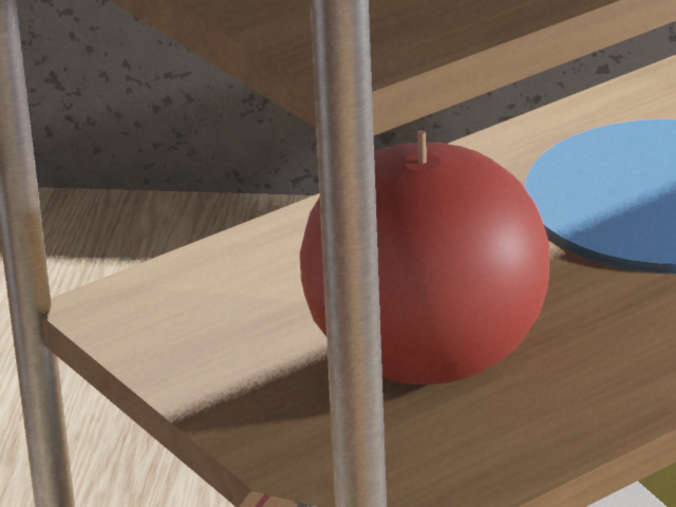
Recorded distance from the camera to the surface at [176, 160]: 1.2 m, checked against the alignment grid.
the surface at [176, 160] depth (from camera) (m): 1.2
